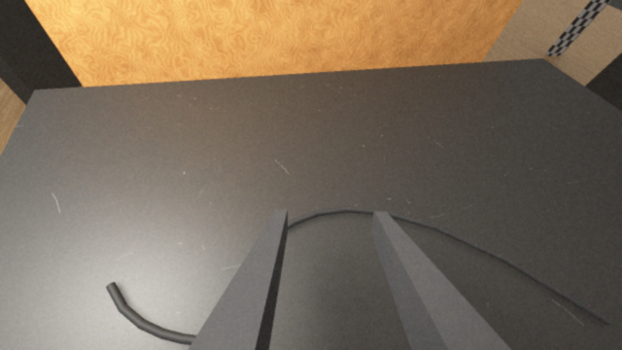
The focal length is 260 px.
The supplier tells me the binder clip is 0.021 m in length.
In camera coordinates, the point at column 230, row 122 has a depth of 0.257 m.
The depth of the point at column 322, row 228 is 0.198 m.
